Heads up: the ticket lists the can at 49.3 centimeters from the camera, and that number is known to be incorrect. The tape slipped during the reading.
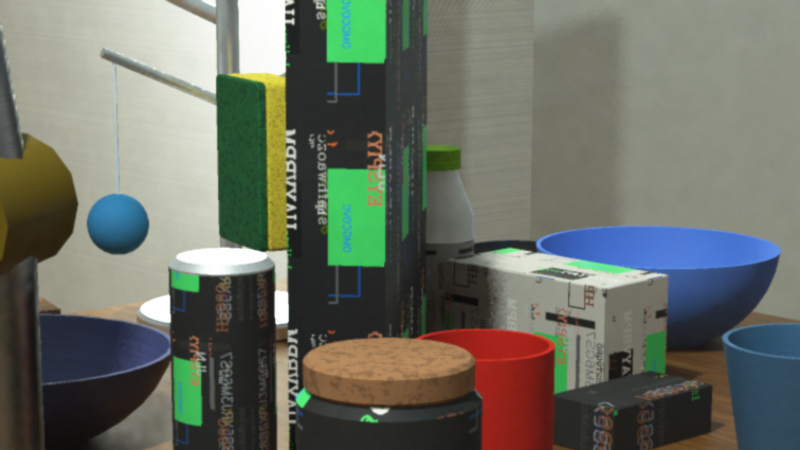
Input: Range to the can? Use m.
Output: That's 1.027 meters.
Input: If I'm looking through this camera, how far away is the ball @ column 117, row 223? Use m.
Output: I'd say 1.425 meters.
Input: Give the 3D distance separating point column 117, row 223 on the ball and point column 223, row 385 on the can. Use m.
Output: Close to 0.433 meters.
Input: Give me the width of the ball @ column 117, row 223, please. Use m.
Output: It measures about 0.042 meters.
